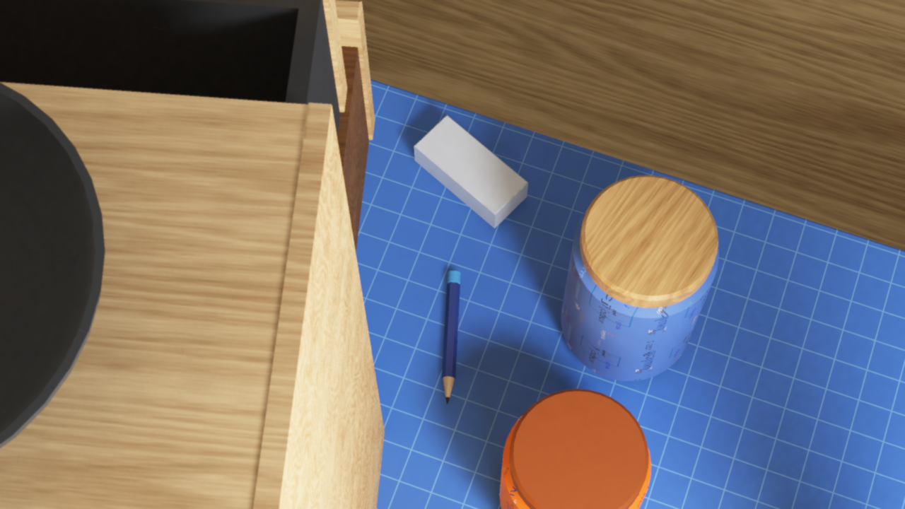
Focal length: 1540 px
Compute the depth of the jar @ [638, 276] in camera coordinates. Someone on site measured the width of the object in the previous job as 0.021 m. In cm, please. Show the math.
Actual size: about 7.7 cm
Edge pixels: (571, 255), (705, 300)
Size in the image = sqrt((705 - 571)^2 + (300 - 255)^2) = 141 px
Depth = focal length * actual size / size in the image = 1540 * 7.7 / 141 = 84.1 cm
